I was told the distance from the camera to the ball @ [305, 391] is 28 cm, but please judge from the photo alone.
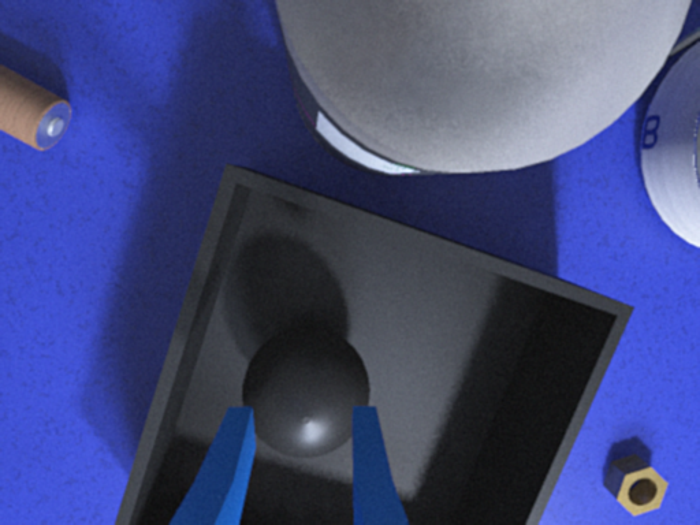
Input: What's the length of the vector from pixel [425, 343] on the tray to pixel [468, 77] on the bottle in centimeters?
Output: 13.7
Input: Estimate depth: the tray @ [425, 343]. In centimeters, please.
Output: 18.9
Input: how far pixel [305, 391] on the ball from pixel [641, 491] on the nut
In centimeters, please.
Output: 16.1
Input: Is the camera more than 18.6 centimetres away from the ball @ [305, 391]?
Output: No.
